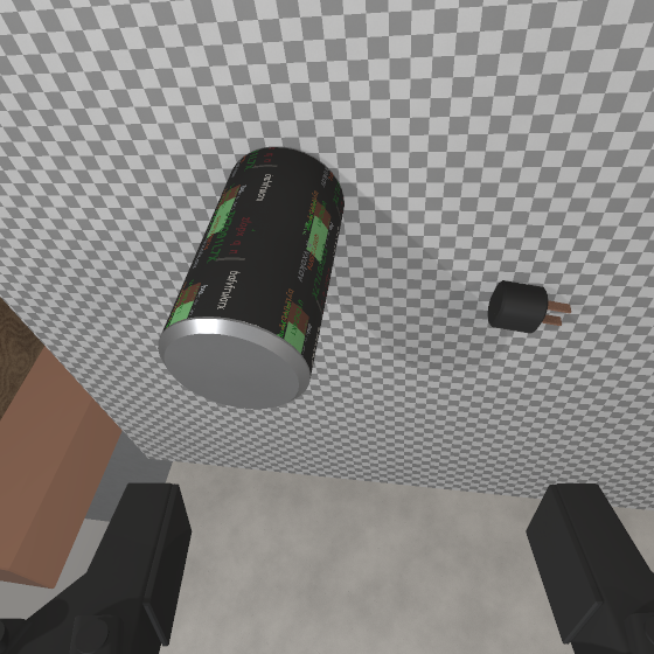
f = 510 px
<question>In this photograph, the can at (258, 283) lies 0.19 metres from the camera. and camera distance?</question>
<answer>The depth is 0.19 metres.</answer>
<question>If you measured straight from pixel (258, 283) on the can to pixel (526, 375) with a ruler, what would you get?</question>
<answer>It comes to 0.245 metres.</answer>
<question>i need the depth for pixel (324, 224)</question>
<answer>The depth is 0.228 metres.</answer>
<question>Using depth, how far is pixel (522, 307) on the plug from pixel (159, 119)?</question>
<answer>I get 0.209 metres.</answer>
